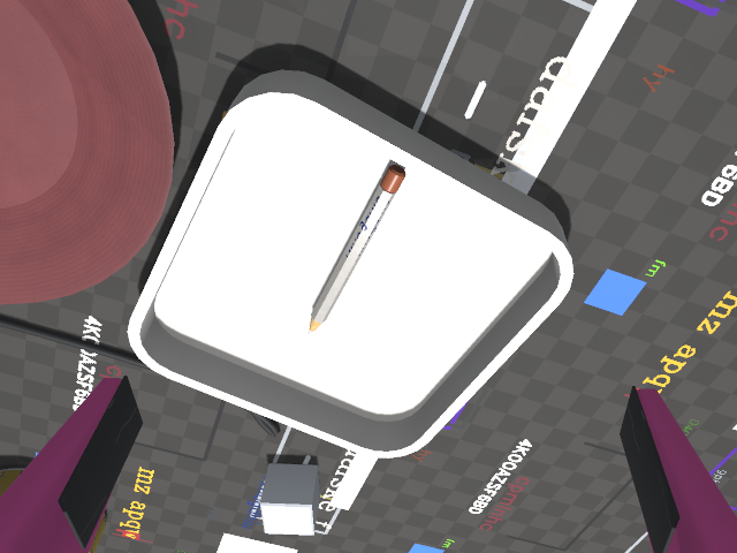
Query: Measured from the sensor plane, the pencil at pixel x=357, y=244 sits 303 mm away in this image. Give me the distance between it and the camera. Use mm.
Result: From what you told me, 303 mm.
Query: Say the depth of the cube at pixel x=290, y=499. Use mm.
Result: The depth is 393 mm.
